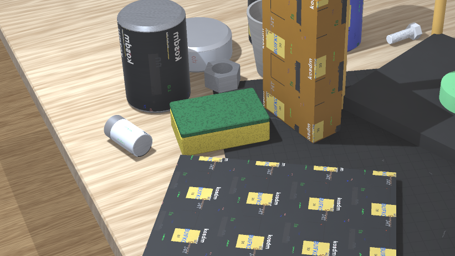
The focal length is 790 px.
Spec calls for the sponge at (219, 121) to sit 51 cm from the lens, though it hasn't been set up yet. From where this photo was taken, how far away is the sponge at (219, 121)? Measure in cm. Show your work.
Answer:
Actual size ≈ 9.9 cm
Edge pixels: (173, 130), (267, 112)
Size in the image = √((267 − 173)² + (130 − 112)²) = 96 px
Depth = focal length × actual size ÷ size in the image = 790 × 9.9 ÷ 96 = 81.5 cm
